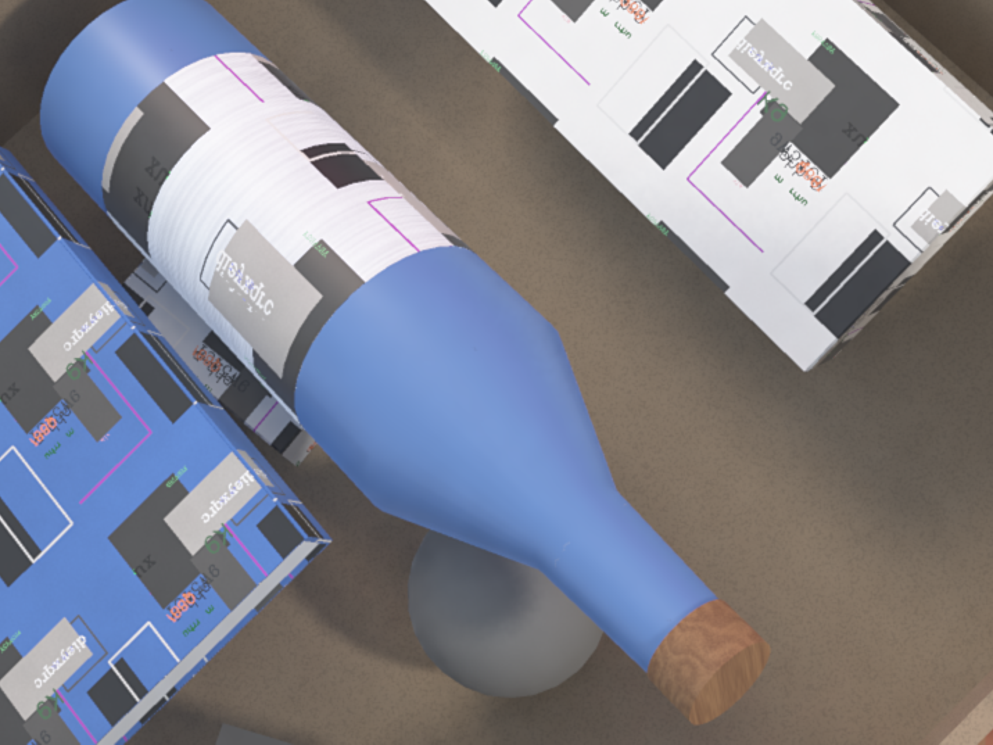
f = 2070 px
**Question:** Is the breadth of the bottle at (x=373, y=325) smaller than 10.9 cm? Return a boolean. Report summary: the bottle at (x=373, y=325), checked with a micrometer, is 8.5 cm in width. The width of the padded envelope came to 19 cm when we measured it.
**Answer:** True

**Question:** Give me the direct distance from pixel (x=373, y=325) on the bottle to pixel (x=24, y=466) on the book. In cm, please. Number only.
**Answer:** 16.6

